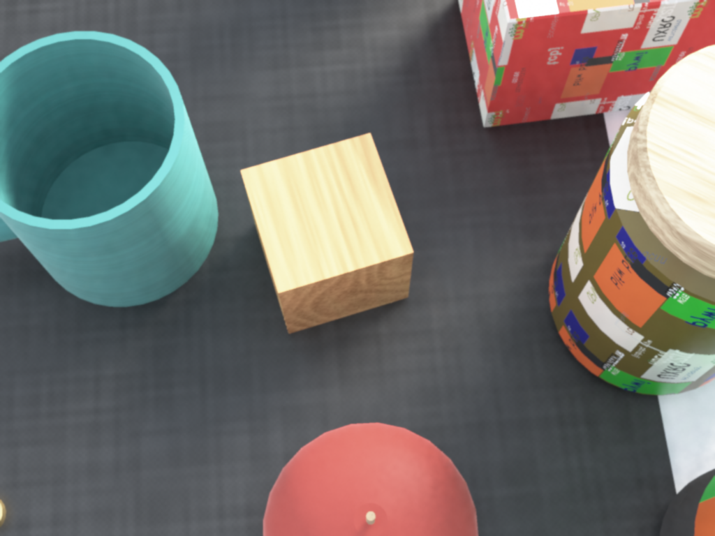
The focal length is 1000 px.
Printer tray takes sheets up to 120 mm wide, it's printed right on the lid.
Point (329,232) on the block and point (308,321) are 44 mm apart.
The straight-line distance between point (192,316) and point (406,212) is 91 mm.
